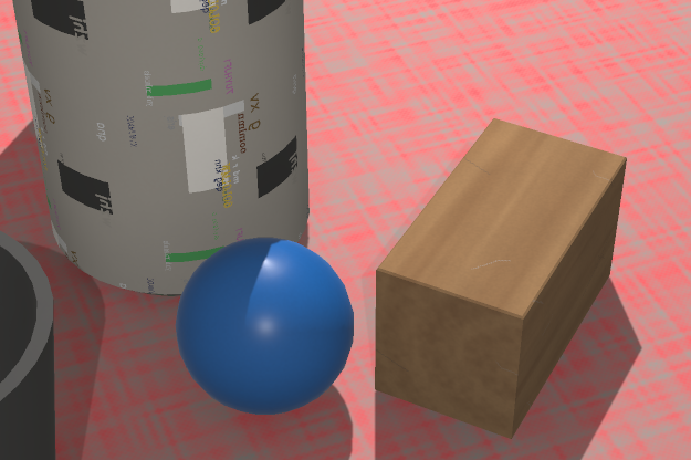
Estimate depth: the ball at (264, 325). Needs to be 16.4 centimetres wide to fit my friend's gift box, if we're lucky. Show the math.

True size ≈ 4.1 cm
Opposite edges: (176, 326), (353, 326)
Size in the image = 353 - 176 = 177 px
Focal length ≈ 1550 px
Distance = focal length · true size / size in the image = 1550 · 4.1 / 177 = 35.9 cm
